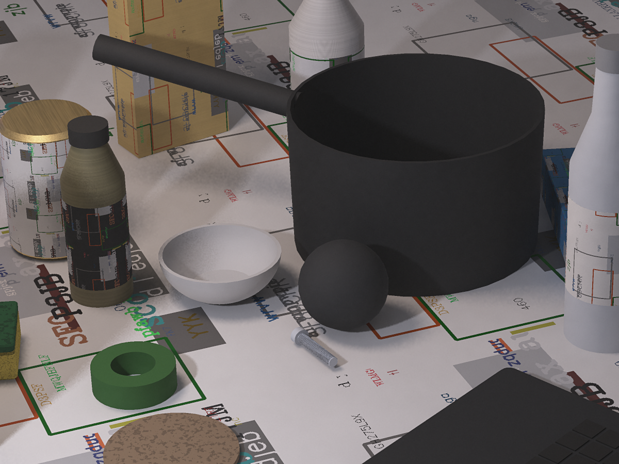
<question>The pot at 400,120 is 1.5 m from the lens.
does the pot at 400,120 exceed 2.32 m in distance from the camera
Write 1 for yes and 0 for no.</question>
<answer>0</answer>
